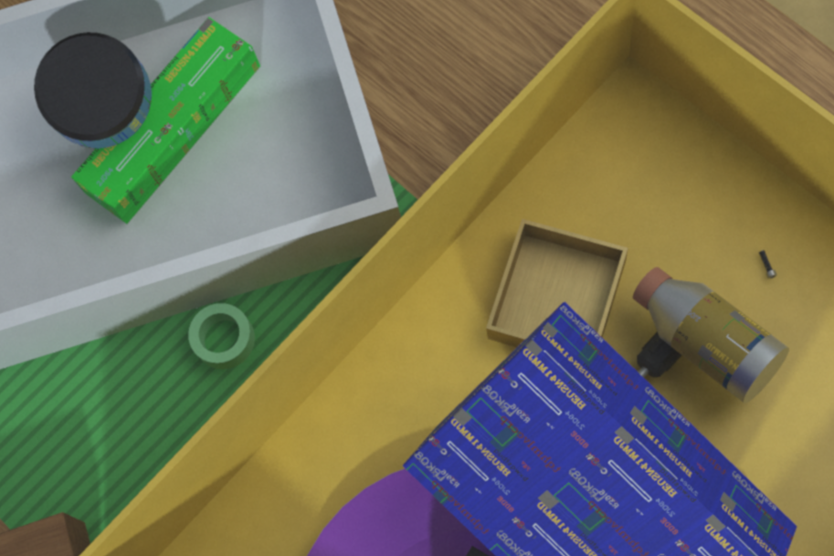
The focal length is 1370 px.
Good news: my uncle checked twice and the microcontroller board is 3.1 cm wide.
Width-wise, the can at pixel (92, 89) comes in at 8.9 cm.
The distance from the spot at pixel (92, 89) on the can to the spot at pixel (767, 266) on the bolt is 53.5 cm.
